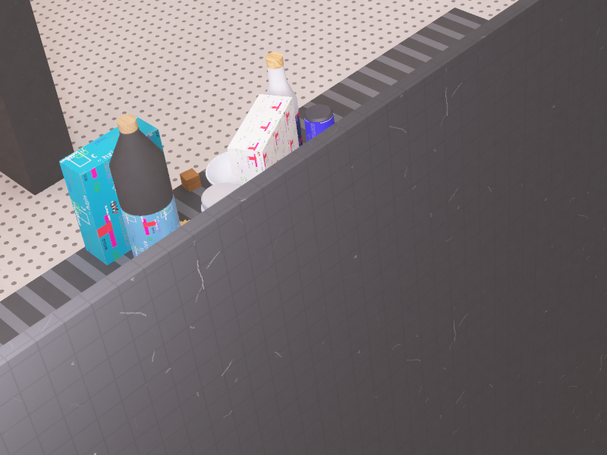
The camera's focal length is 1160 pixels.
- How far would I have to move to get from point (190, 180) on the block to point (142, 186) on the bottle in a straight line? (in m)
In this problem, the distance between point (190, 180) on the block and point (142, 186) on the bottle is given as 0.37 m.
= 0.37
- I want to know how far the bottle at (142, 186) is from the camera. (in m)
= 2.11
